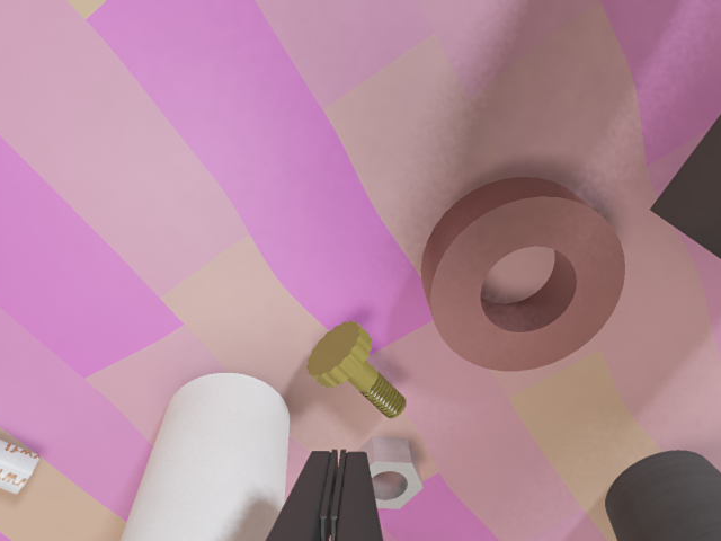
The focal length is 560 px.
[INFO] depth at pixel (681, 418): 236 millimetres
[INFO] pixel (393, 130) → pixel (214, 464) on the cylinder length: 114 millimetres
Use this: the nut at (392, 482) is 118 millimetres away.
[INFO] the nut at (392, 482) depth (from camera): 118 millimetres
